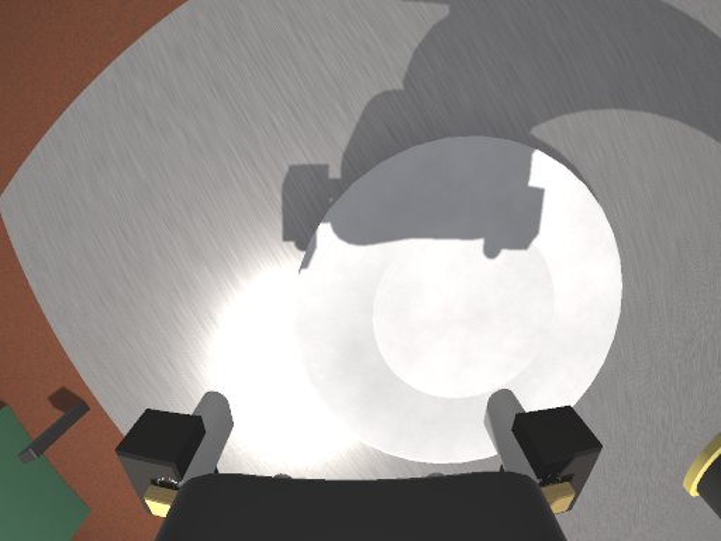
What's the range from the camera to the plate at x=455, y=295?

8.2in

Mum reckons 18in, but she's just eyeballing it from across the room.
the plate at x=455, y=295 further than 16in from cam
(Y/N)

N

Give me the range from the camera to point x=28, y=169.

7.7in

